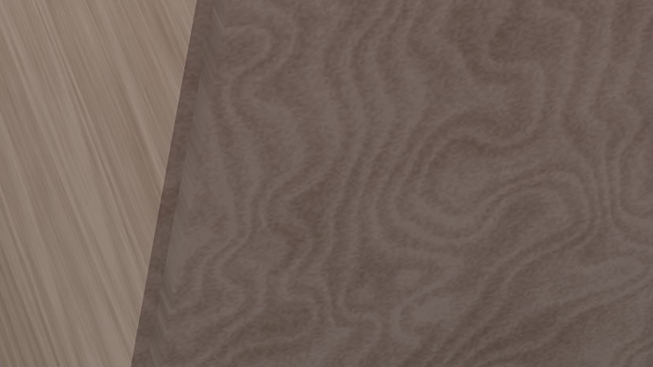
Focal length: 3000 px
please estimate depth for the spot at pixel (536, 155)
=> In camera coordinates, the spot at pixel (536, 155) has a depth of 604 mm.
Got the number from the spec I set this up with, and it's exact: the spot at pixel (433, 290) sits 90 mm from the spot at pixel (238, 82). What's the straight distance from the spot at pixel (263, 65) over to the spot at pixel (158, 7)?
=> The distance from the spot at pixel (263, 65) to the spot at pixel (158, 7) is 26 mm.
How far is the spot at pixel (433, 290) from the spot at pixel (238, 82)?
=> The spot at pixel (433, 290) and the spot at pixel (238, 82) are 90 mm apart.
